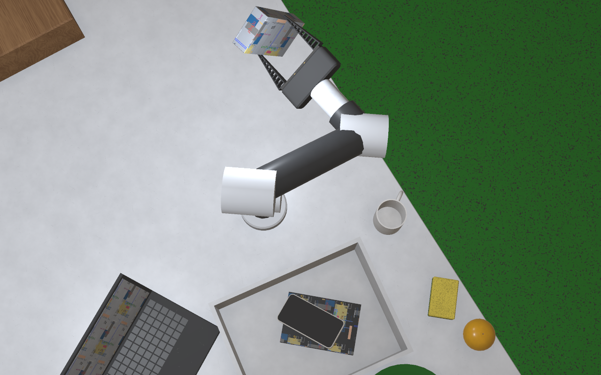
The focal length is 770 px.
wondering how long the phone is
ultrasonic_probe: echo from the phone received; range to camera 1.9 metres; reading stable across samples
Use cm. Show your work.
Distance = 190.0 cm (as stated)
Endpoints: (283, 305), (338, 336)
Apparent size = √((338 − 283)² + (336 − 305)²) = 63 px
Actual size = distance × apparent size ÷ focal length = 190.0 × 63 ÷ 770 = 15.5 cm
